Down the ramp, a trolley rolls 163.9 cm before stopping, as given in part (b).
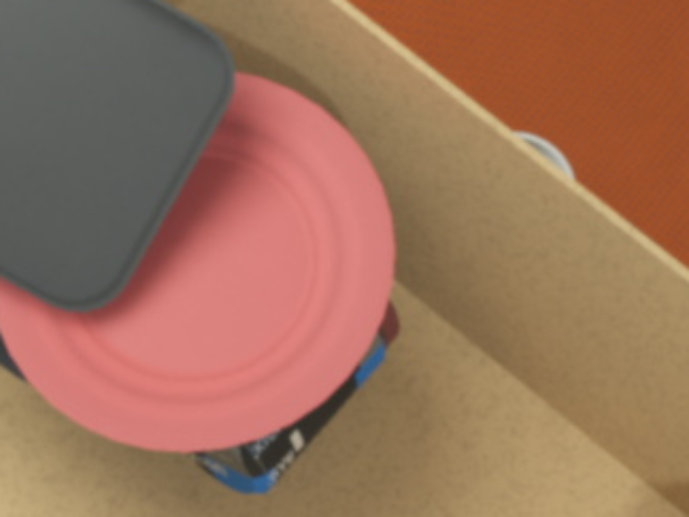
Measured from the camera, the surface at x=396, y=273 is 110.3 cm away.
